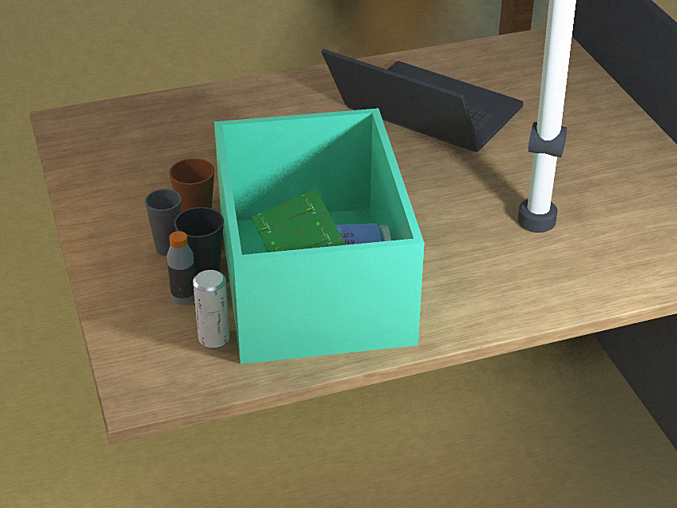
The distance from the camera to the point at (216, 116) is 2.61 m.
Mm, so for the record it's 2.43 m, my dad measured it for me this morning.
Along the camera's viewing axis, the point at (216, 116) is 2.43 m out.
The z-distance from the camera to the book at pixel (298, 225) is 1.91 m.
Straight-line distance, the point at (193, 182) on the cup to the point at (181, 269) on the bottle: 0.27 m.
